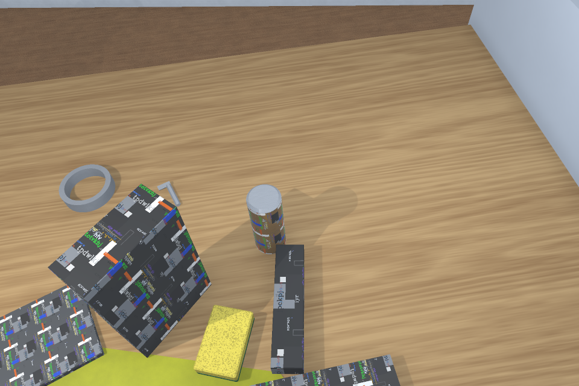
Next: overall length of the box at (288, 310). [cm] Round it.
About 20 cm.

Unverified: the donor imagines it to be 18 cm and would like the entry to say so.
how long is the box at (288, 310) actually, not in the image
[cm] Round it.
About 20 cm.

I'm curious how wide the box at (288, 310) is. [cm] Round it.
About 4 cm.

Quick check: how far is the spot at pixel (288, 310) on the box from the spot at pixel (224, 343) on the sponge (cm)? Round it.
About 10 cm.

